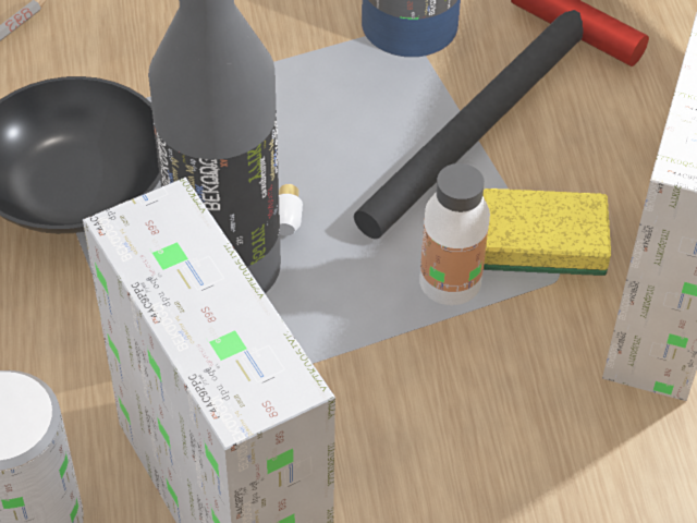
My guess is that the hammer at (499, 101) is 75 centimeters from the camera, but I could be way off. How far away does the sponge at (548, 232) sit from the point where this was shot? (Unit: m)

1.11

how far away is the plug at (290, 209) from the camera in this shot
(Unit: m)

1.124

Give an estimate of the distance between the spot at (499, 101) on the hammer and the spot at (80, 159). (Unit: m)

0.308

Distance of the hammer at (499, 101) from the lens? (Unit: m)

1.187

